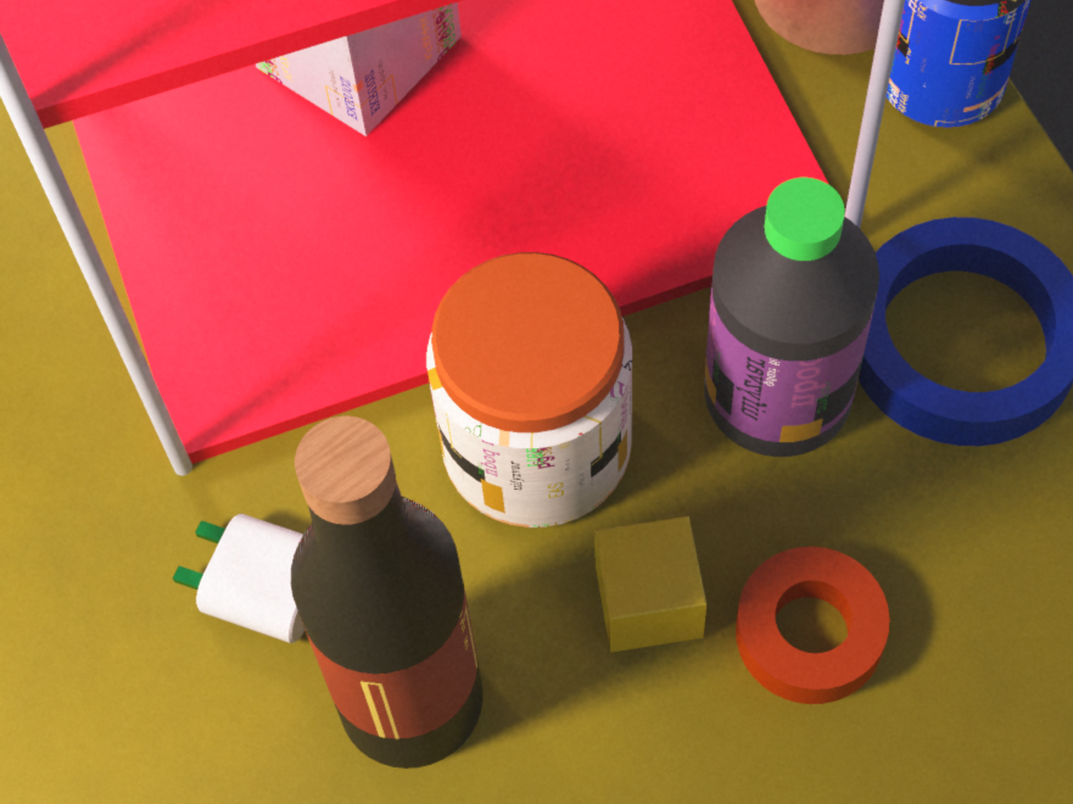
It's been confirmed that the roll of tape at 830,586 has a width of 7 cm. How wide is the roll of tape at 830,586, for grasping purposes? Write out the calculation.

Physical span ≈ 7.0 cm (as stated)
So the width is 7.0 cm.
